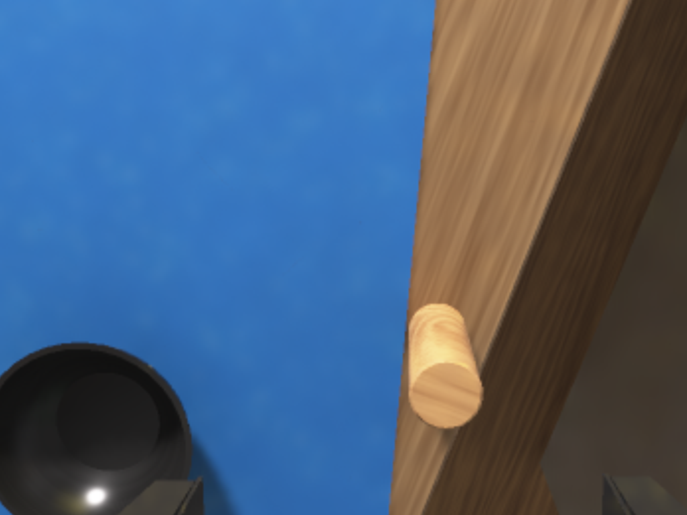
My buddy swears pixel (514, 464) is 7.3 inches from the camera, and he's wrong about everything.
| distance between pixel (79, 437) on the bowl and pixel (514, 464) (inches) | 42.2 |
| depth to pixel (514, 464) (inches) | 53.2 |
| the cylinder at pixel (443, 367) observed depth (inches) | 11.7 |
